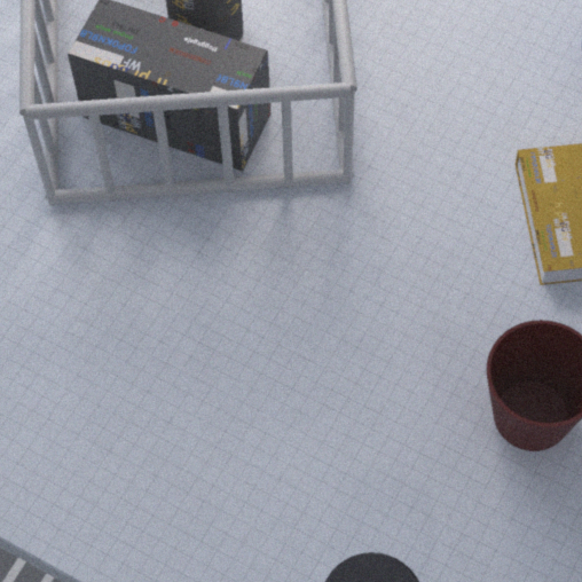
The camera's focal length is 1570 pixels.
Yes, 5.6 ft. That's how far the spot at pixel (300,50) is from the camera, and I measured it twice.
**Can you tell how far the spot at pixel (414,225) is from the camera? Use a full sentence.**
Along the camera's viewing axis, the spot at pixel (414,225) is 5.3 ft out.

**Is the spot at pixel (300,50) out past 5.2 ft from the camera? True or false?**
True.

